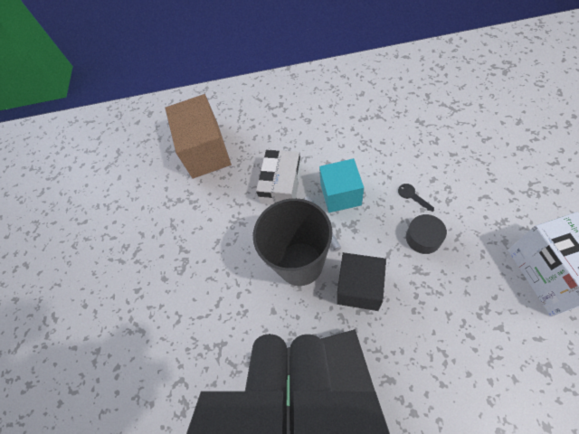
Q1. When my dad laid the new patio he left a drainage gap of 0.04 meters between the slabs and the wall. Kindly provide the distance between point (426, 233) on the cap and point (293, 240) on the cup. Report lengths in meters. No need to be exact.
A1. 0.16

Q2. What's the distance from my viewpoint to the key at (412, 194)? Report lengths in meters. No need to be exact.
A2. 0.47

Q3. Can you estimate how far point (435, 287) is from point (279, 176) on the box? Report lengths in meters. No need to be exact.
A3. 0.23

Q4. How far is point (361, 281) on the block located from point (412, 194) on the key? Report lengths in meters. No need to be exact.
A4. 0.16

